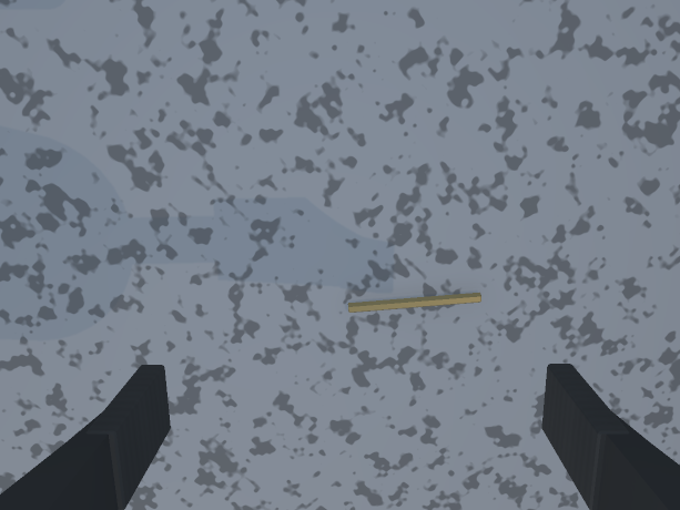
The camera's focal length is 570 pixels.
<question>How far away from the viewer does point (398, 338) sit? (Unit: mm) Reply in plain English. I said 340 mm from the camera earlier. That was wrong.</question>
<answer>It's 259 mm away.</answer>
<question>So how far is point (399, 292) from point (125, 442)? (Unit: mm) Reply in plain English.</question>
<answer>My estimate is 147 mm.</answer>
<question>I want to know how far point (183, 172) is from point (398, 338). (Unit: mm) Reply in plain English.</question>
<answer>I get 119 mm.</answer>
